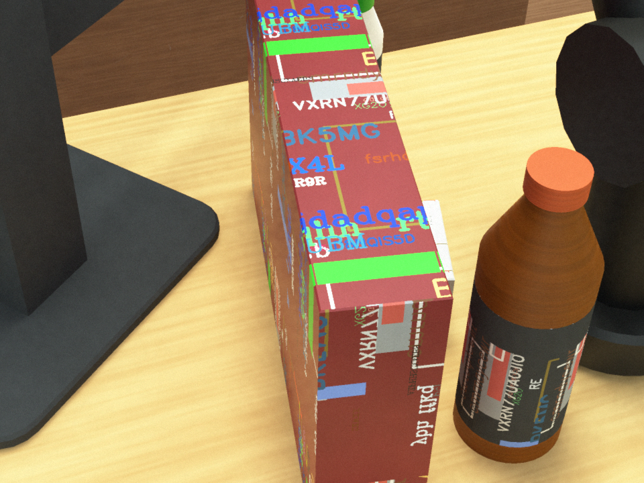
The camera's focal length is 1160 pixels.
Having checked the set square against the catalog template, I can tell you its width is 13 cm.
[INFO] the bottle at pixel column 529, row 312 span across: 5.8 cm
